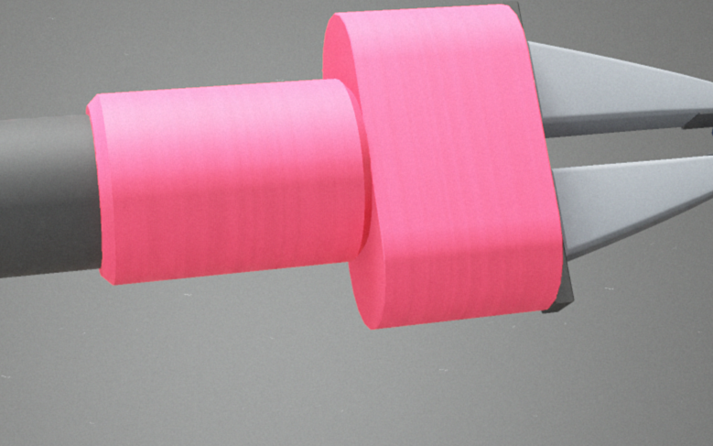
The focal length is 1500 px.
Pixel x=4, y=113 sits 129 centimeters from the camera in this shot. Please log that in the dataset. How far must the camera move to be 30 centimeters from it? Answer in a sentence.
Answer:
That would be 99 centimeters.
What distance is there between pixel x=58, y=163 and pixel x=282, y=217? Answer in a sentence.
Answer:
The 3D distance between pixel x=58, y=163 and pixel x=282, y=217 comes to 5 centimeters.
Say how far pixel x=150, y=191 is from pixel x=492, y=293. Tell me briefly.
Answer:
Straight-line distance, pixel x=150, y=191 to pixel x=492, y=293: 9 centimeters.
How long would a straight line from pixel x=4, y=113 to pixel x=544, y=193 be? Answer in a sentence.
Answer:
The straight-line distance between pixel x=4, y=113 and pixel x=544, y=193 is 98 centimeters.
